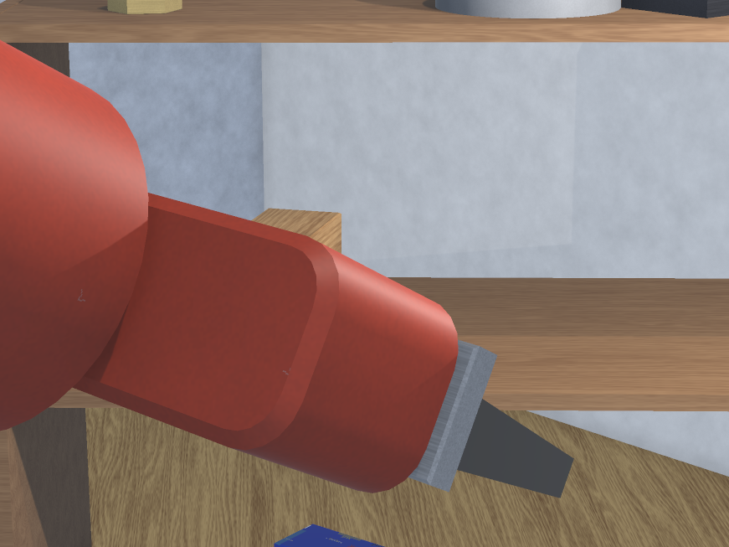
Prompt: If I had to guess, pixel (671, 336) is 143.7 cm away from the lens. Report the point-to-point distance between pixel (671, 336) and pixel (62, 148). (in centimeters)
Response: 98.6 centimetres.

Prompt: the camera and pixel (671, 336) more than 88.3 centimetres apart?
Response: Yes.

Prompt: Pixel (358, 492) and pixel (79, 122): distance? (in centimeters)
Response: 303.4 centimetres.

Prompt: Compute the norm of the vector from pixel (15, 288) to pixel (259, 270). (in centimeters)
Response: 3 centimetres.

